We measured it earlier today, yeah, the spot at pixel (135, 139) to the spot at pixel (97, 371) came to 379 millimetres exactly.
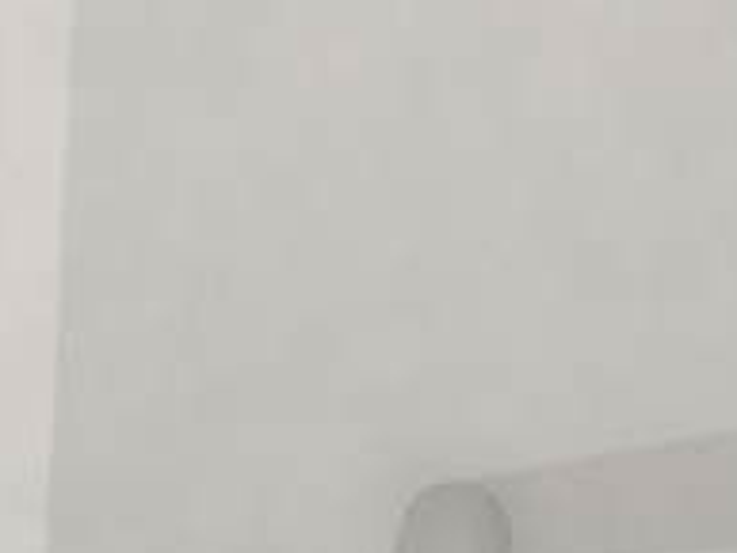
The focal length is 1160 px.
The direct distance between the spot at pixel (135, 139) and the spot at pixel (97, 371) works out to 379 millimetres.
